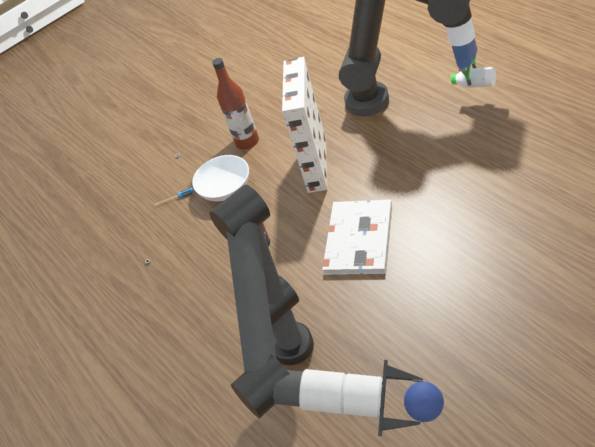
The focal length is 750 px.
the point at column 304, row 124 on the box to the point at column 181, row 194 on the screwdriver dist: 1.6 ft
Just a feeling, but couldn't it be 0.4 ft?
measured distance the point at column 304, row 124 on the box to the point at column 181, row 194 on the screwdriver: 1.6 ft
